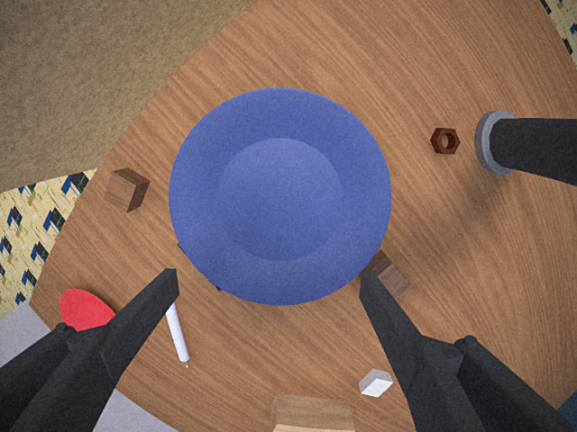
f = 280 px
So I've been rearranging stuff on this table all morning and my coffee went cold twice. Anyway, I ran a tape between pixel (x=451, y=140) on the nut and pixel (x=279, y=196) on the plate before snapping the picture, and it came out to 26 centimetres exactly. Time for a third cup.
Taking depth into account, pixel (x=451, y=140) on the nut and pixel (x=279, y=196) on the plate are 26 centimetres apart.
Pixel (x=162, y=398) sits 49 centimetres from the camera.
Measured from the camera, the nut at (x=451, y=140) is 34 centimetres away.
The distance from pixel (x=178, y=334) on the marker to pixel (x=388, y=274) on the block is 35 centimetres.
